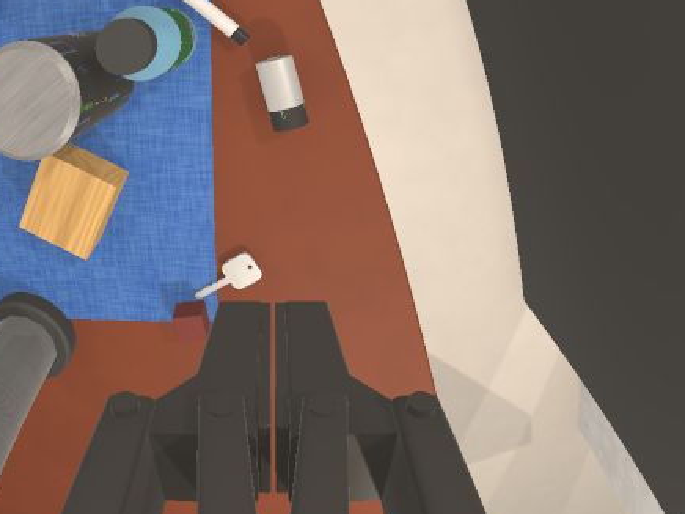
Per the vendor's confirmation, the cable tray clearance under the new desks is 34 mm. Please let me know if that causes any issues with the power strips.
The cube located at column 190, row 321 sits 396 mm from the camera.
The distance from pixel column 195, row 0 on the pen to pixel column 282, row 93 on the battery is 88 mm.
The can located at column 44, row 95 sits 214 mm from the camera.
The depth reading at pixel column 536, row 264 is 1072 mm.
